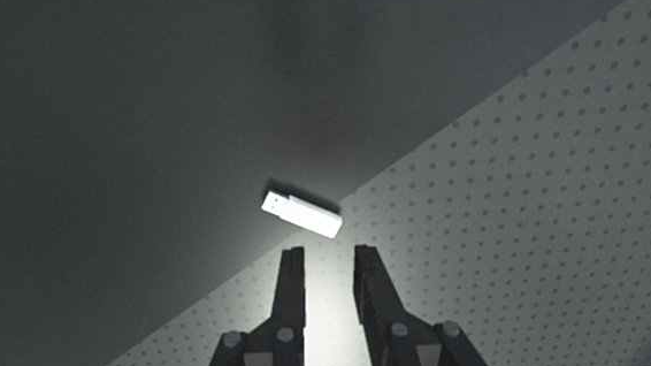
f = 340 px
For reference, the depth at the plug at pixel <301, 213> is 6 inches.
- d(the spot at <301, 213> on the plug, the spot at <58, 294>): 5.3 inches
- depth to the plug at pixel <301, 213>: 6 inches
